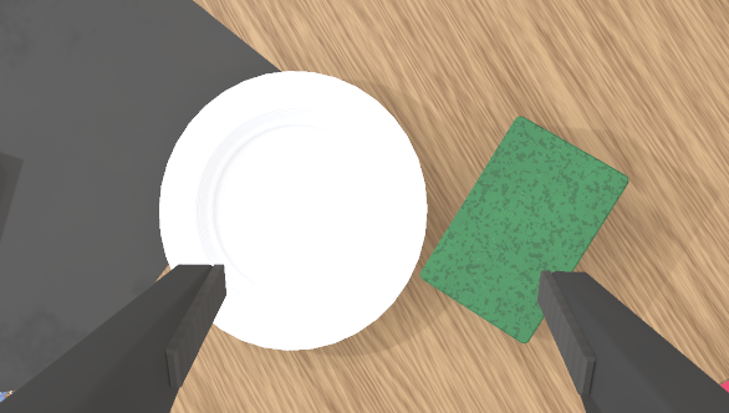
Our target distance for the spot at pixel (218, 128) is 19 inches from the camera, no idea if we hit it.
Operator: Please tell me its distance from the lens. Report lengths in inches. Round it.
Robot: ~15 inches
